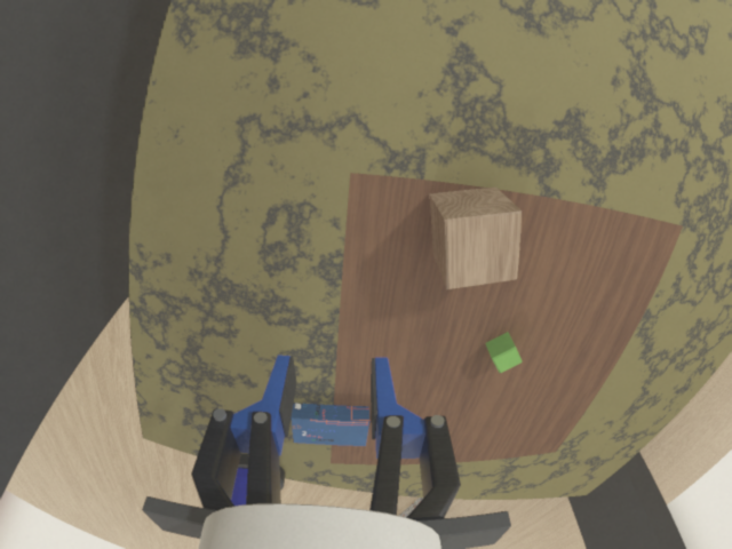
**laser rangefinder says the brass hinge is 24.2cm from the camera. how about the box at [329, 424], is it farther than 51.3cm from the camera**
No

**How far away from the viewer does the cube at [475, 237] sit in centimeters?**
Roughly 22.3cm

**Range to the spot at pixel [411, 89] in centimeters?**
Roughly 22.3cm

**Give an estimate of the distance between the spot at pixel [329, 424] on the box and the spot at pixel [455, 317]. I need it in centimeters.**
Roughly 16.9cm

